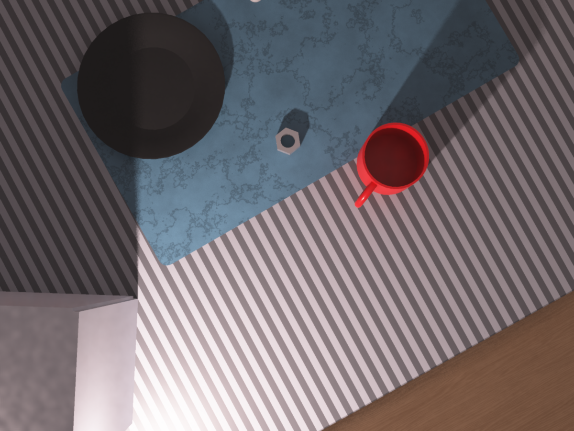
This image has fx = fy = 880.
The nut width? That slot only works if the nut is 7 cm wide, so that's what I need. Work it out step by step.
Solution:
Depth: about 122.8 cm
Opposite edges: (276, 142), (299, 139)
Span in pixels = sqrt((299 - 276)^2 + (142 - 139)^2) = 23 px
Physical span = depth * span in pixels / focal length = 122.8 * 23 / 880 = 3.2 cm
